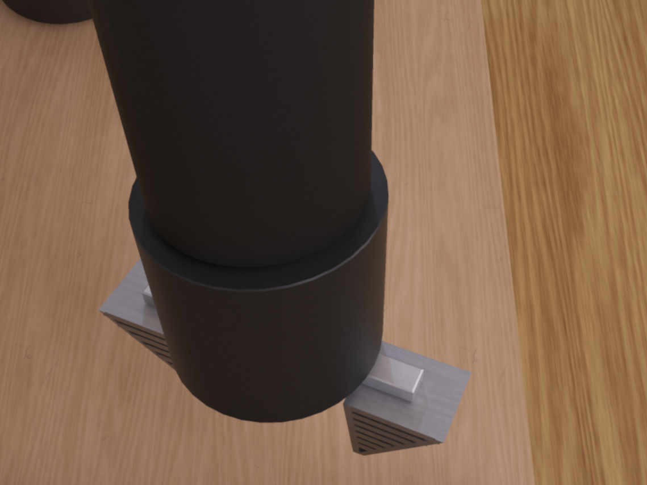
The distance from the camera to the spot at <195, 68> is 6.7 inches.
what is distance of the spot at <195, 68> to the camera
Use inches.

6.7 inches

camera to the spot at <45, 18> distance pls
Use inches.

26.3 inches

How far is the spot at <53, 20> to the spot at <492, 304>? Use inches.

17 inches

